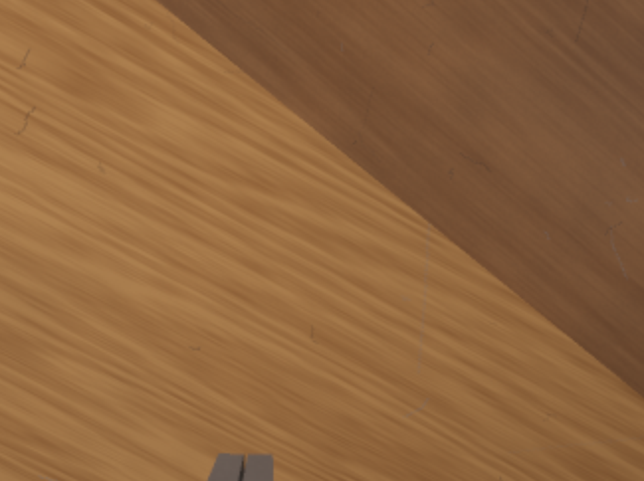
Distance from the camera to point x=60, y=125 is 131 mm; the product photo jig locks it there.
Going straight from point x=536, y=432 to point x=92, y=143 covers 113 mm.
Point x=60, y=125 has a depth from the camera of 131 mm.
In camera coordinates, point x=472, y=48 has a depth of 127 mm.
